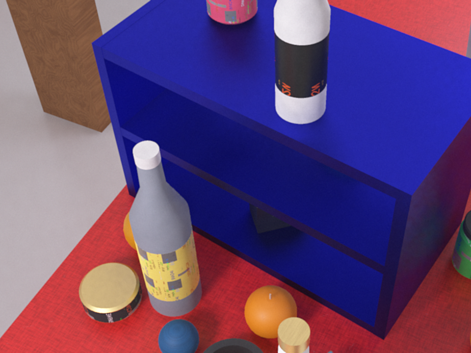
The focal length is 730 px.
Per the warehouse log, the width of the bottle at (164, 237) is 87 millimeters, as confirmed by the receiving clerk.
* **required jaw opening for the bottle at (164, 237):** 87 millimeters
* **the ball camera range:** 1146 millimeters
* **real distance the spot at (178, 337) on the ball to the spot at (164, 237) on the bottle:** 176 millimeters
